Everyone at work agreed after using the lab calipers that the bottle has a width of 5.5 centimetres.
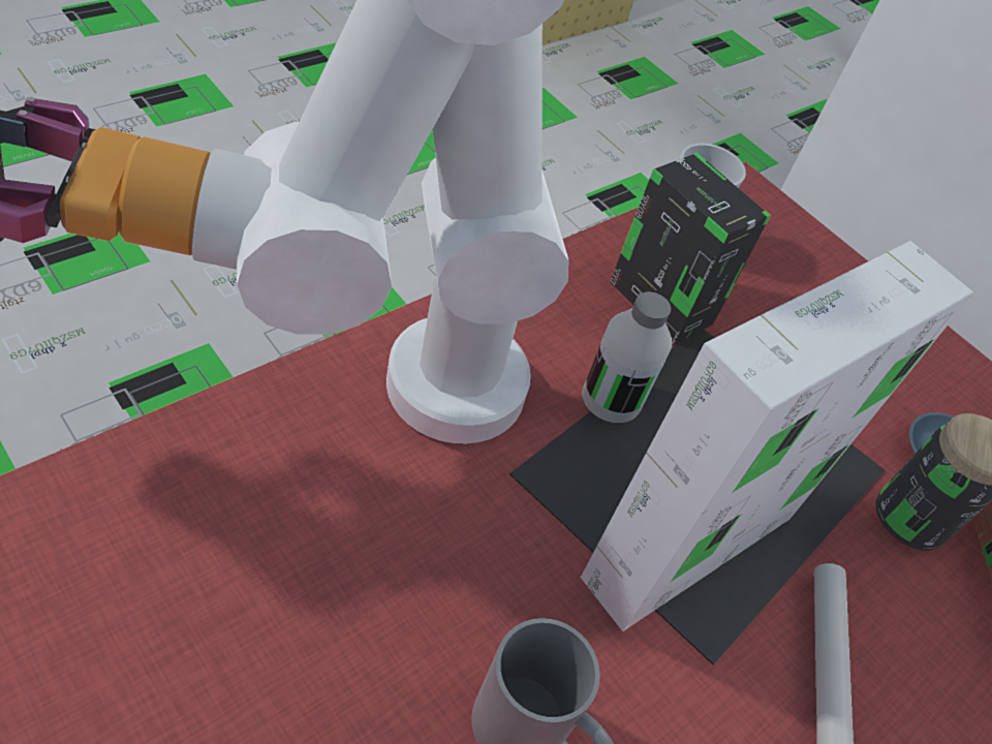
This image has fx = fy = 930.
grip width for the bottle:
5.5 centimetres
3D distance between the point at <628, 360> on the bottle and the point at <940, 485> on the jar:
26.9 centimetres
